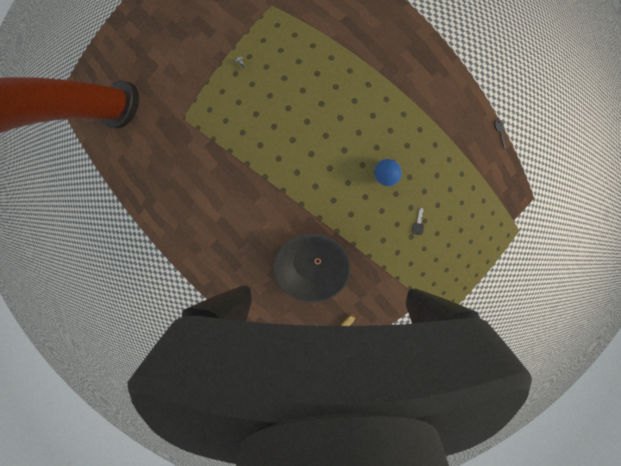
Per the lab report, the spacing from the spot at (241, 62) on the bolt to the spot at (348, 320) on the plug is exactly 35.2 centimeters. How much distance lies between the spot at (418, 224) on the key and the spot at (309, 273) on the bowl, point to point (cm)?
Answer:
15cm
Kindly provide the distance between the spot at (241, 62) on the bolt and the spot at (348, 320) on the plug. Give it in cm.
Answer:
35.2cm
